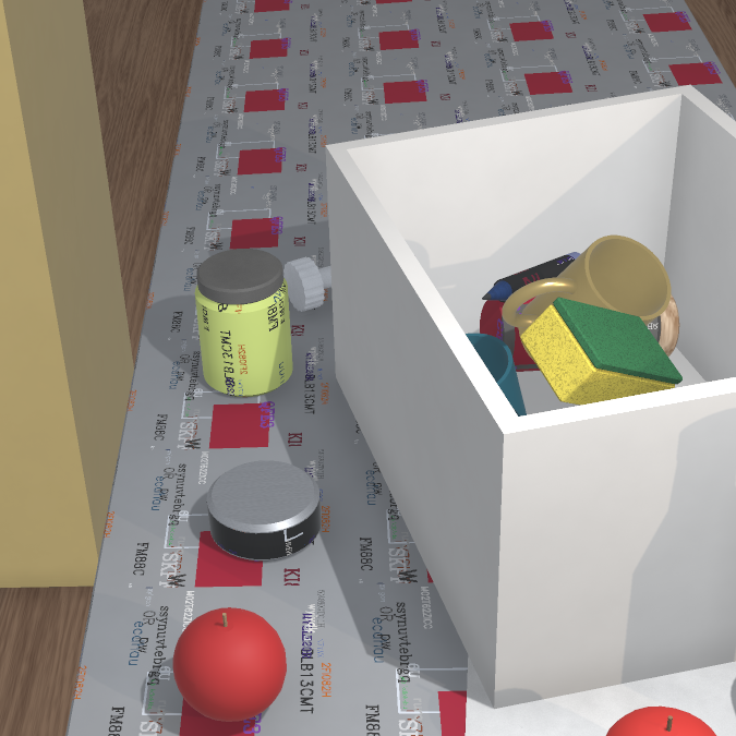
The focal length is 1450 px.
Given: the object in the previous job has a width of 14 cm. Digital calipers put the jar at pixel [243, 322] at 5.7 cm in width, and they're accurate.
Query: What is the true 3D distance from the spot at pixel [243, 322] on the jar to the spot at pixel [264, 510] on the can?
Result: approx. 14.9 cm
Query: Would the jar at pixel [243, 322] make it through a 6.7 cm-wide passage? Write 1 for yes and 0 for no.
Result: 1
